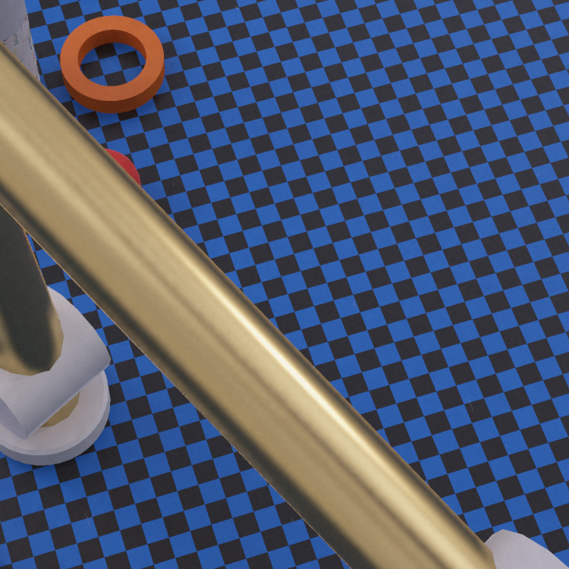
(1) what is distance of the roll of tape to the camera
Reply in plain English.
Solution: The roll of tape is at a depth of 1.72m.
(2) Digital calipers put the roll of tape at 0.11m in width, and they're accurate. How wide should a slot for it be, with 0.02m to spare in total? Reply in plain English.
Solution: Going by the figure you gave, it's 0.13m.
